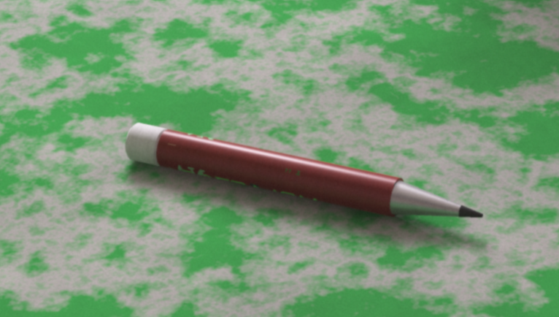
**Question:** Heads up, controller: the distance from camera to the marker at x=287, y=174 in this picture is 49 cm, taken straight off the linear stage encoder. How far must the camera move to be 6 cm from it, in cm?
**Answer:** 43 cm.

